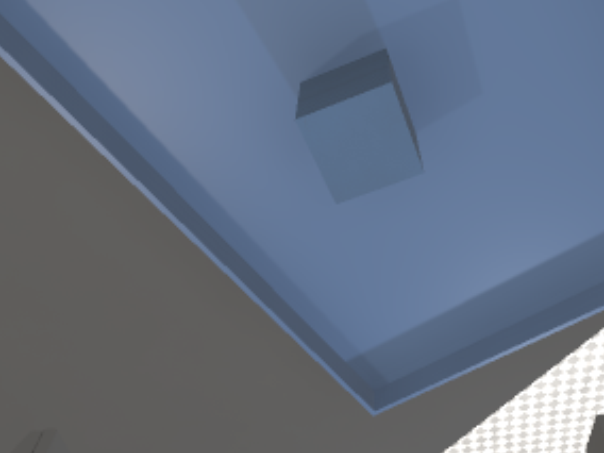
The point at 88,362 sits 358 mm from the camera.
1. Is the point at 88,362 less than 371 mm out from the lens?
Yes
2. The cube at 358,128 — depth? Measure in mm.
230
